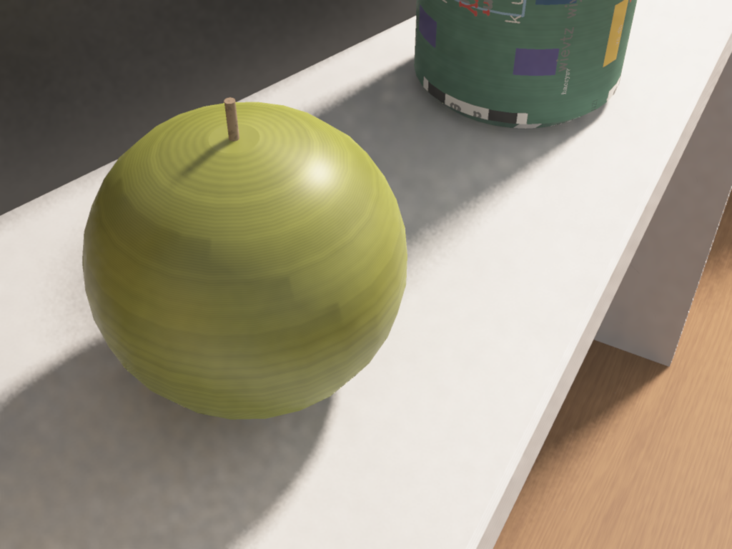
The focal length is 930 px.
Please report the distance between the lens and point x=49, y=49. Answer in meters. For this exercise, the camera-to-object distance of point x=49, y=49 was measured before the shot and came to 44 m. 44 m can't be right. It looks like about 0.295 m.
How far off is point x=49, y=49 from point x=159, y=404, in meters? approximately 0.123 m
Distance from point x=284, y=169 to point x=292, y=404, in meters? approximately 0.057 m
